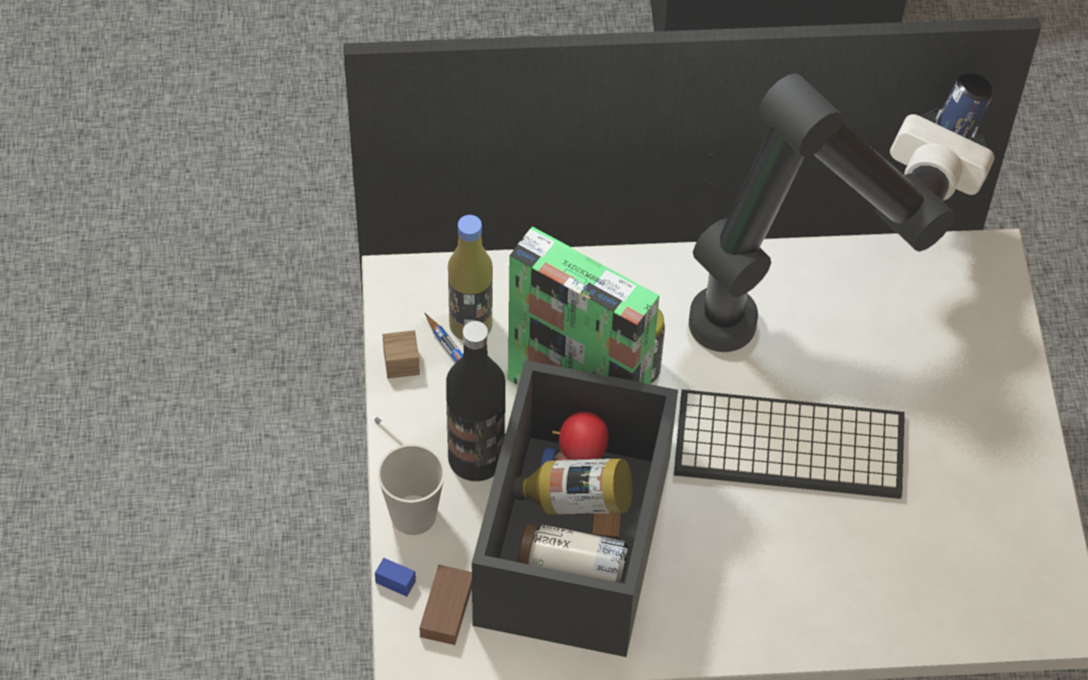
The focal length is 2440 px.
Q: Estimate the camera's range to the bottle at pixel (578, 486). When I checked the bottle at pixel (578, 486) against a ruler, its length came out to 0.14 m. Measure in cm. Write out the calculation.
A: Physical size = 14.0 cm (given)
Edges: (513, 488), (631, 485)
Size in pixels = √((631 - 513)² + (488 - 485)²) = 118 px
Distance = focal length × physical size / size in pixels = 2440 × 14.0 / 118 = 289.5 cm
